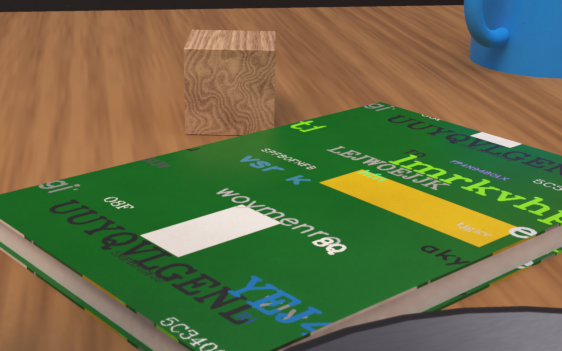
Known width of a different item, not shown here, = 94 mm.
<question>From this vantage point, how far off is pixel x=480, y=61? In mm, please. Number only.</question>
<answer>567</answer>
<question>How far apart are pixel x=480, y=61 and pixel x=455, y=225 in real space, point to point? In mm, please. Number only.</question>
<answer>281</answer>
